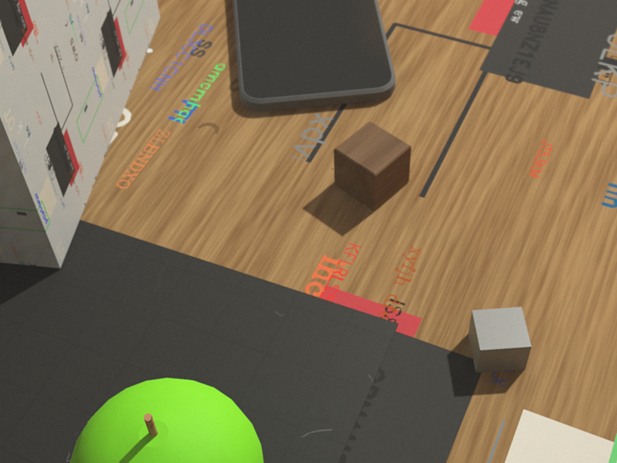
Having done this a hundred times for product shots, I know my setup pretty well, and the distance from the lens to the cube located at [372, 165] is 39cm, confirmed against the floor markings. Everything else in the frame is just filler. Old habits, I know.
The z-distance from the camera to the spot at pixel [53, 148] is 37.1cm.
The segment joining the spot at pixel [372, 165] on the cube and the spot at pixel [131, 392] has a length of 15cm.
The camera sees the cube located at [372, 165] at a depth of 39cm.
